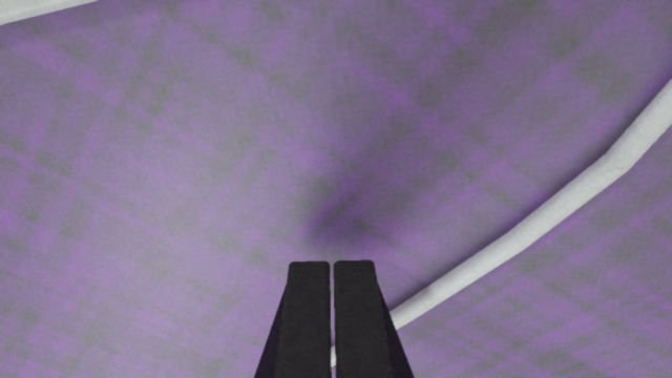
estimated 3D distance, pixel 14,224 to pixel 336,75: 7.8 cm.
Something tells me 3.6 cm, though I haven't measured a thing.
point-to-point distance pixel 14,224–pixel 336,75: 7.8 cm.
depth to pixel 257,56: 7.4 cm.
